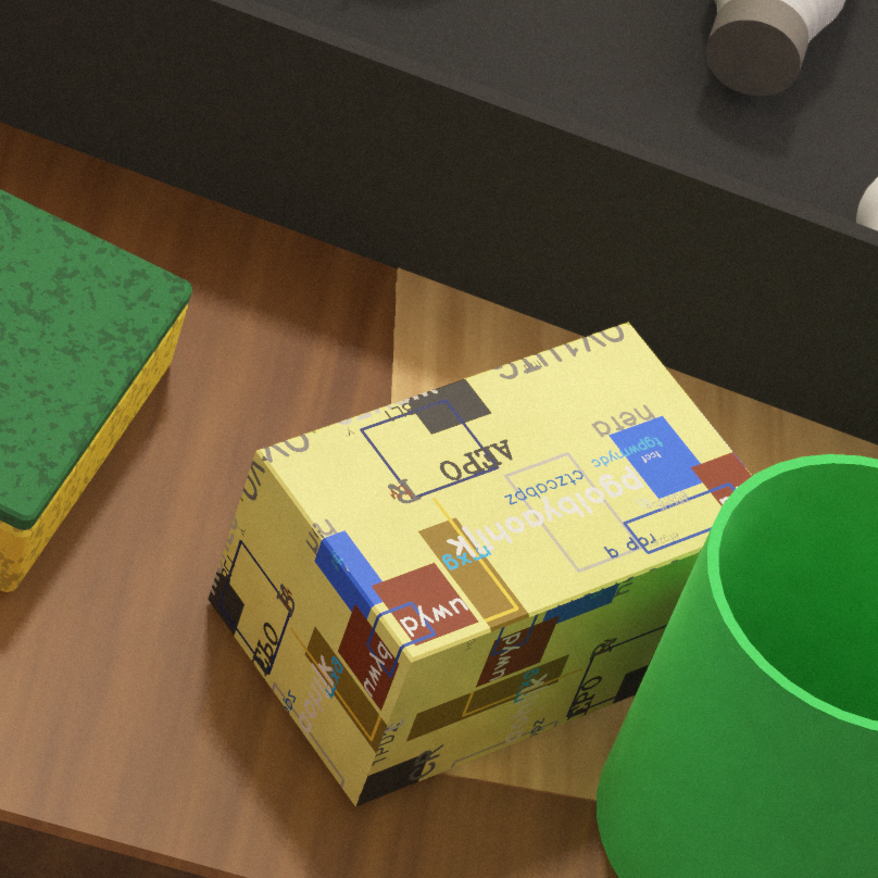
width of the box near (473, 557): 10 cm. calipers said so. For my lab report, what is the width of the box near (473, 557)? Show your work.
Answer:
True size = 10.0 cm (your figure)
No estimate is needed, so the answer is 10.0 cm.
